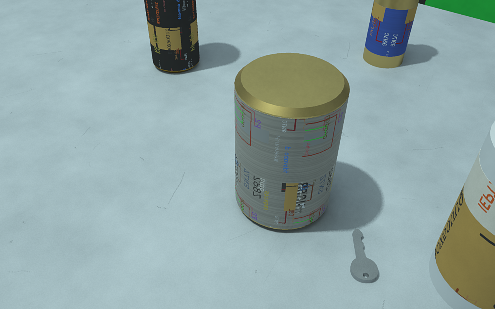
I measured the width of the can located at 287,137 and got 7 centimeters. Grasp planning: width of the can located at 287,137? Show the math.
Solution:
True size = 7.0 cm, as given
Answer: 7.0 cm
